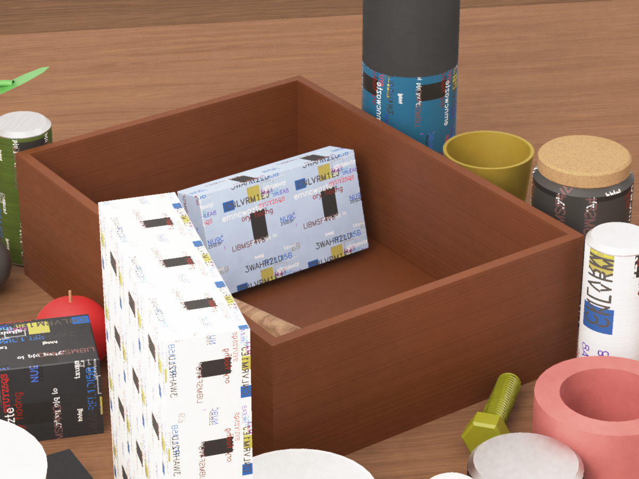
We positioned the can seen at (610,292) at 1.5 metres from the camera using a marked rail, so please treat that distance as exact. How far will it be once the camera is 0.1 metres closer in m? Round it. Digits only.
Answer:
1.4
